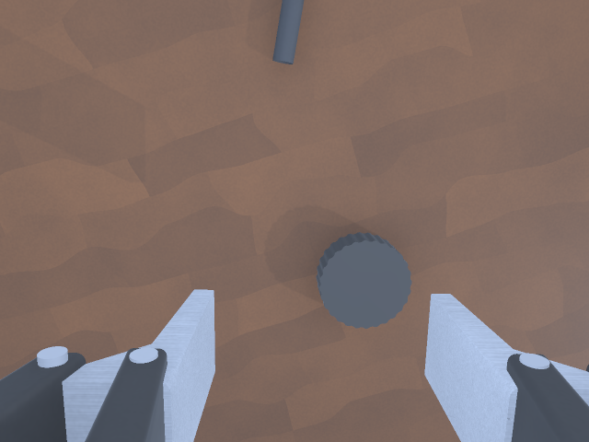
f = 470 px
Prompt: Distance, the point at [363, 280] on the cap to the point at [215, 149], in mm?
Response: 66 millimeters

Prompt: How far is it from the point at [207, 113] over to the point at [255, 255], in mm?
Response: 51 millimeters

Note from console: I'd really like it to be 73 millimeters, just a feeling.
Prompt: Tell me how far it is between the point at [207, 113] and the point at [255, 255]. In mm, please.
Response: 51 millimeters

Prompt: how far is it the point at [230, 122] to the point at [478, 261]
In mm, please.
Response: 100 millimeters

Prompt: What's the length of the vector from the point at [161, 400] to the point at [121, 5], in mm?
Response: 124 millimeters

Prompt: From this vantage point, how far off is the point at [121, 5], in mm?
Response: 146 millimeters

